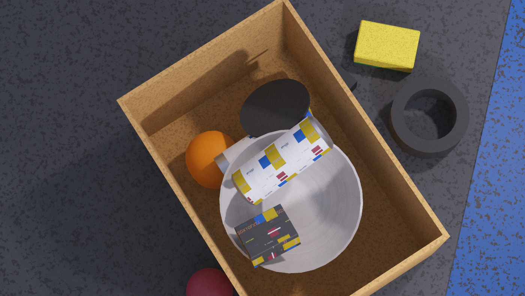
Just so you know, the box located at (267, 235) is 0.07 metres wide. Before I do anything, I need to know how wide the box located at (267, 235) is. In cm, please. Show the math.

True size = 7.0 cm (your figure)
No estimate is needed, so the answer is 7.0 cm.
